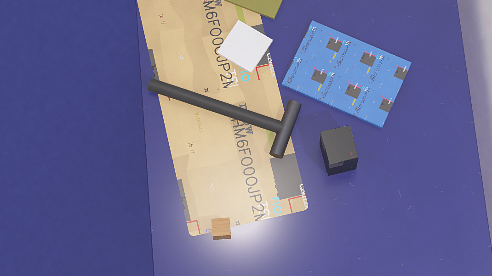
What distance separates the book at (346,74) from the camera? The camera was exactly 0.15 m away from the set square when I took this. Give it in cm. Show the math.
True span ≈ 20.9 cm
Edges: (296, 52), (396, 95)
Apparent span = √((396 - 296)² + (95 - 52)²) = 109 px
Focal length ≈ 1360 px
Depth = focal length · true span / apparent span = 1360 · 20.9 / 109 = 260.8 cm
